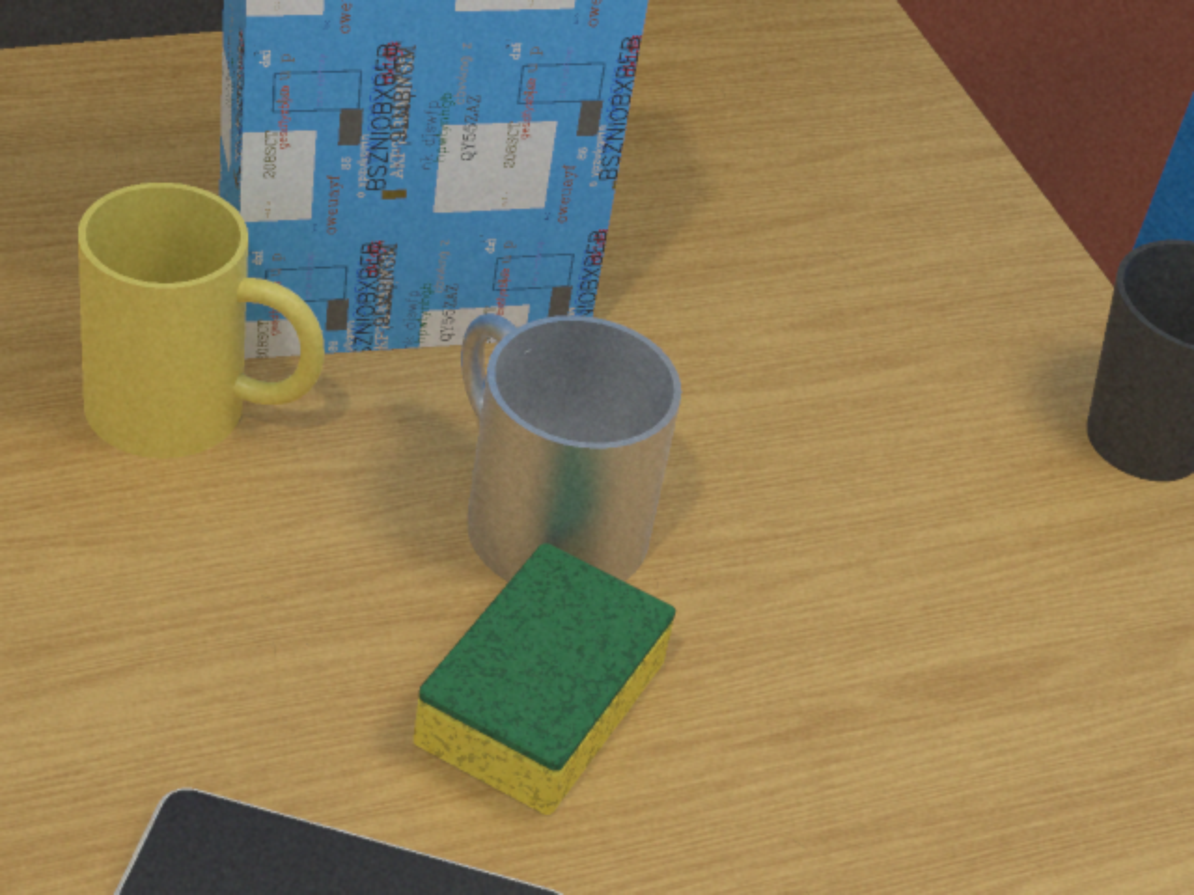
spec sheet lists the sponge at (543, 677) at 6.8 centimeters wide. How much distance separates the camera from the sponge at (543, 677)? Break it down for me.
Physical size = 6.8 cm (from the question)
Edges: (474, 623), (615, 727)
Apparent size = √((615 - 474)² + (727 - 623)²) = 175 px
Focal length ≈ 2230 px
Distance from the camera = focal length · physical size / apparent size = 2230 · 6.8 / 175 = 86.7 cm
